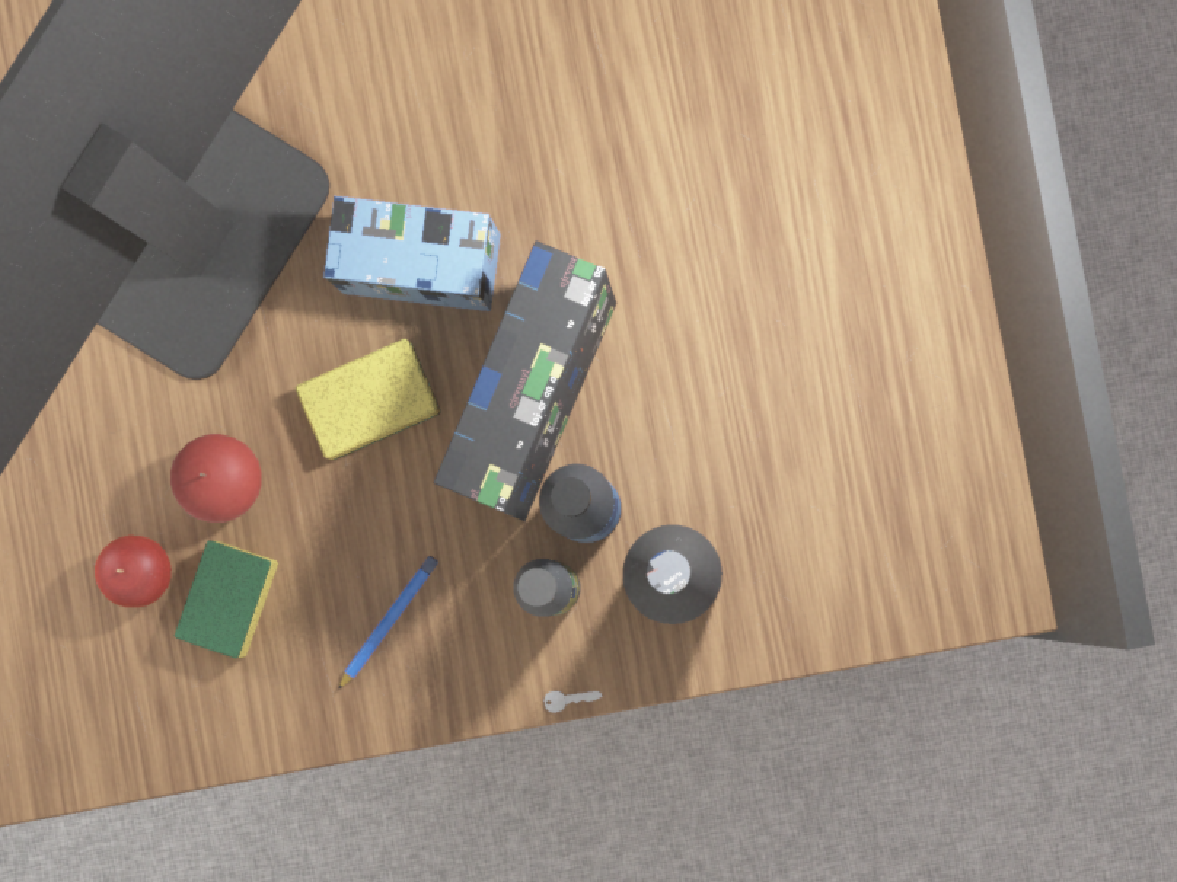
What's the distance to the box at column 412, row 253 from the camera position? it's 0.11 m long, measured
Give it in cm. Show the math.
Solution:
Actual size ~ 11.0 cm (given)
Edge pixels: (328, 243), (495, 263)
Apparent size = sqrt((495 - 328)**2 + (263 - 243)**2) = 168 px
Focal length ~ 1770 px
Depth = focal length * actual size / apparent size = 1770 * 11.0 / 168 = 115.9 cm
